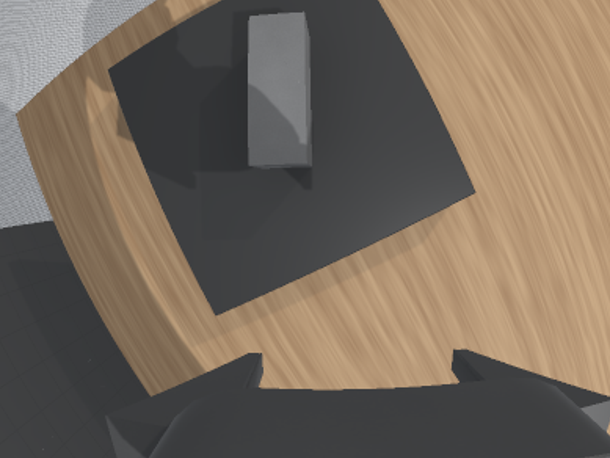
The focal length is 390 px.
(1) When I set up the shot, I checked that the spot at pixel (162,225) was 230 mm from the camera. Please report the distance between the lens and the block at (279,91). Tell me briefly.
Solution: 157 mm.
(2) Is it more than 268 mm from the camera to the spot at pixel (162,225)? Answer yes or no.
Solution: No
